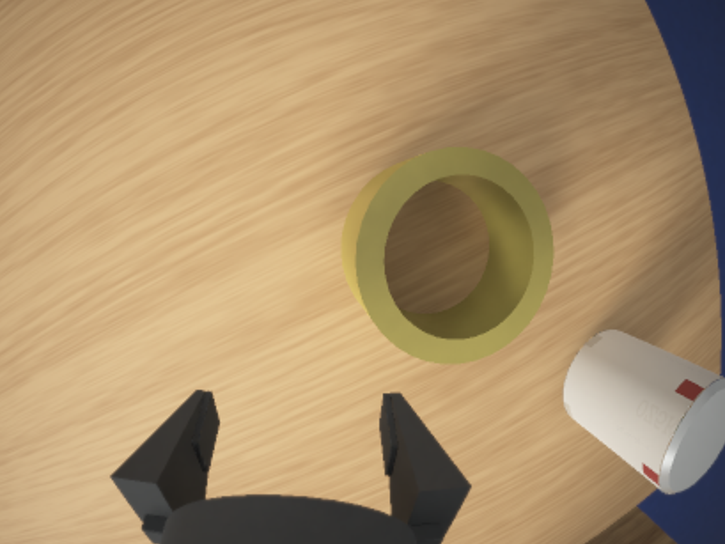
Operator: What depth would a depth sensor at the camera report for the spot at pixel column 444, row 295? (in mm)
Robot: About 235mm.
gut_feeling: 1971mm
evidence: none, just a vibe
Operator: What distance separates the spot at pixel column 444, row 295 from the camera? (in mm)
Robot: About 235mm.
